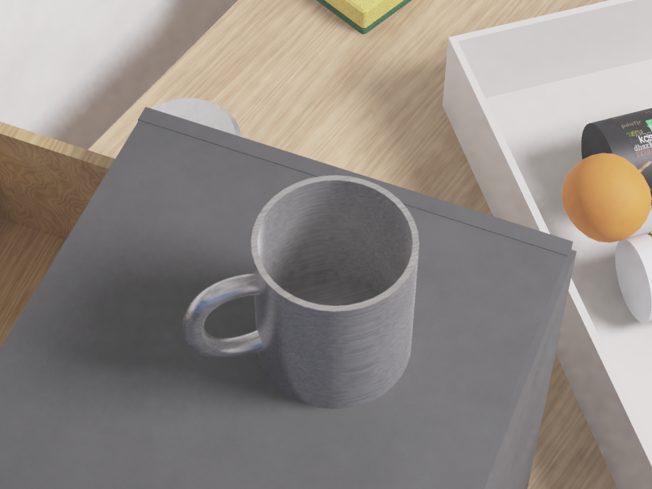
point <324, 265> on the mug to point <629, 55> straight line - 51.9 cm
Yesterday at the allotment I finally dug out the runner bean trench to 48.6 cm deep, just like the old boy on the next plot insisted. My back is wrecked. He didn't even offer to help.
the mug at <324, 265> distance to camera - 87.3 cm
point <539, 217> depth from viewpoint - 114.1 cm
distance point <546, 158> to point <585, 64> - 9 cm
